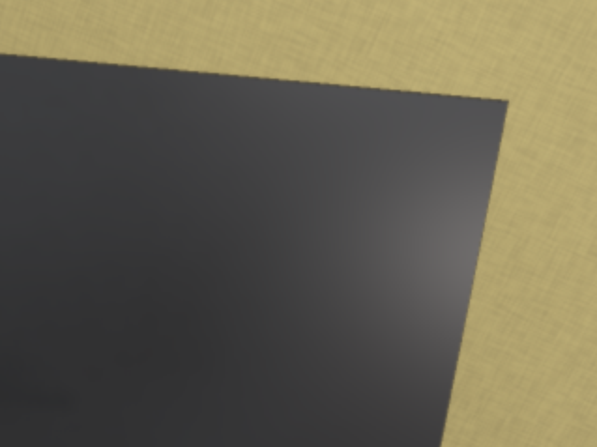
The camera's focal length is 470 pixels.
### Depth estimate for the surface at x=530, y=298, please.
Roughly 258 mm

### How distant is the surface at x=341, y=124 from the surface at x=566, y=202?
Roughly 151 mm

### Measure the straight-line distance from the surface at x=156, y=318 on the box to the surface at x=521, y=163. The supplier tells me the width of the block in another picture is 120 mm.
Roughly 187 mm

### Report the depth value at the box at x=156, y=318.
Roughly 146 mm

